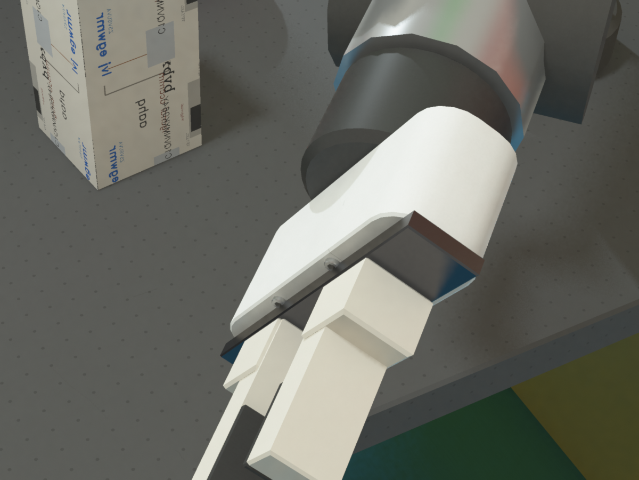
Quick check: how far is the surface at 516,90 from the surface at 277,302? 10.3 centimetres
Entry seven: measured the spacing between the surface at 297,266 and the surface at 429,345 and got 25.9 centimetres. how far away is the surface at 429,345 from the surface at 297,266 25.9 centimetres
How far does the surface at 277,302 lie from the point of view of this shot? 36.9 centimetres
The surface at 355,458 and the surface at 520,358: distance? 94.2 centimetres
